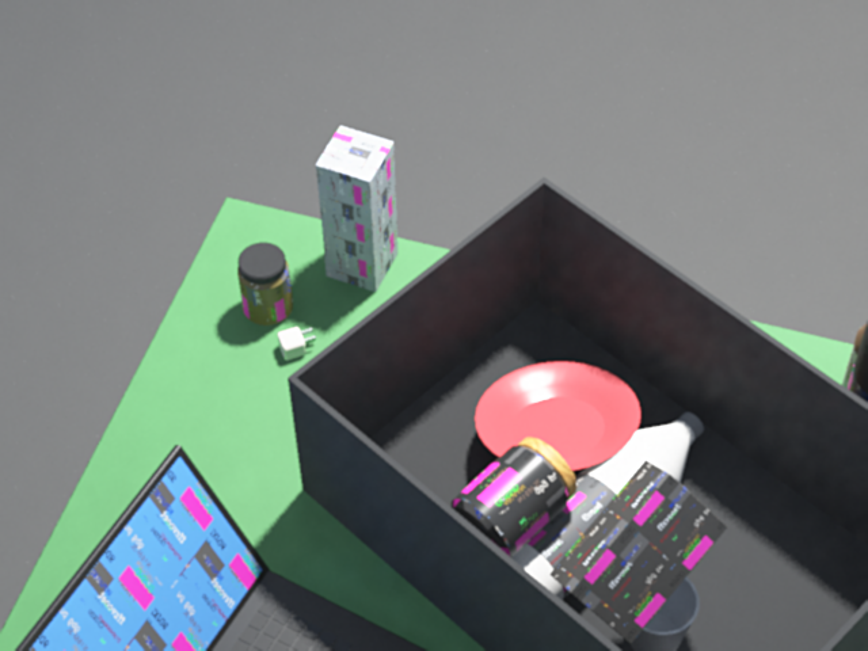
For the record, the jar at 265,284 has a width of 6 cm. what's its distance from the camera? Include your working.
Actual span ≈ 6.0 cm (your figure)
Edges: (240, 287), (289, 280)
Span in the image = √((289 - 240)² + (287 - 280)²) = 49 px
Focal length ≈ 1730 px
Distance from the camera = focal length · actual span / span in the image = 1730 · 6.0 / 49 = 211.8 cm
